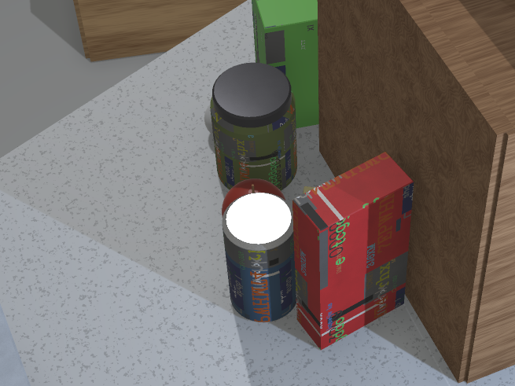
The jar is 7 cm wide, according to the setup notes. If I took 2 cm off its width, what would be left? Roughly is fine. 5 cm
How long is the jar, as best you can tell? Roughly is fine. approx. 10 cm
